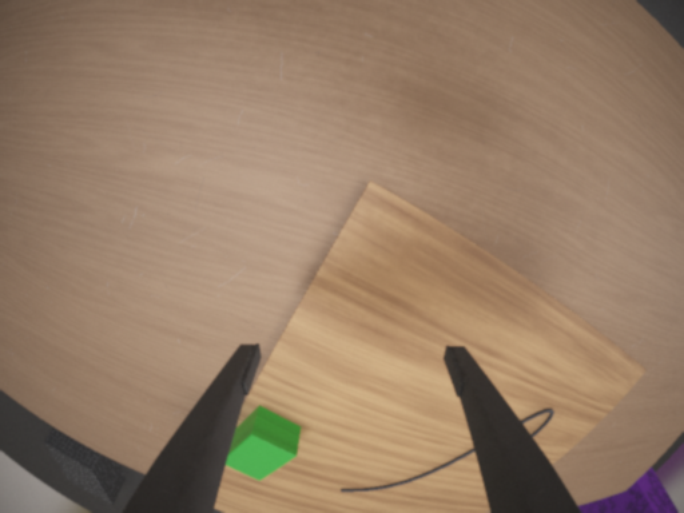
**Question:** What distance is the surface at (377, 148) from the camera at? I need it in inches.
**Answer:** ~6.2 in

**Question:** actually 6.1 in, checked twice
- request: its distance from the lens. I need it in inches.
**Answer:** 6.1 in

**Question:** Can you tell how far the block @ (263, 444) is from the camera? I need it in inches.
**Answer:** ~7.6 in

